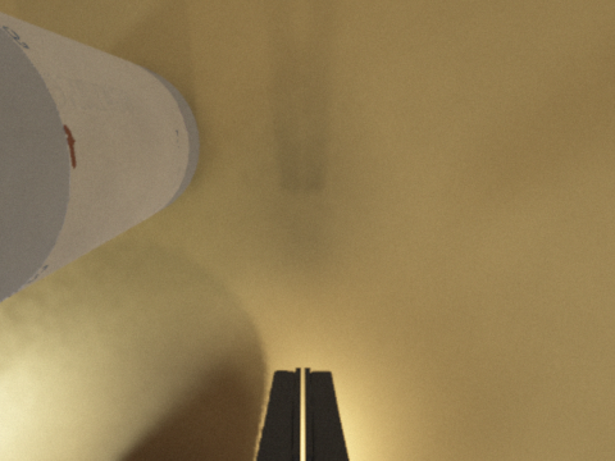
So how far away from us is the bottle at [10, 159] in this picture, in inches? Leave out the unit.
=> 2.1
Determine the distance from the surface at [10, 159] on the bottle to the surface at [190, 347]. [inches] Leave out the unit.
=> 4.8
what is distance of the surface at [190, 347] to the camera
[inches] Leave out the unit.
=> 6.6
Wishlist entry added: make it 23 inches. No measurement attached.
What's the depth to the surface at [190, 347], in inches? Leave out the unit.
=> 6.6
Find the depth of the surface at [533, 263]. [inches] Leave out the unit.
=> 6.4
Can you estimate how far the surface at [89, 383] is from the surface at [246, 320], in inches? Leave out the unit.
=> 2.4
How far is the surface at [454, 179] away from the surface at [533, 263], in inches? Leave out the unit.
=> 1.5
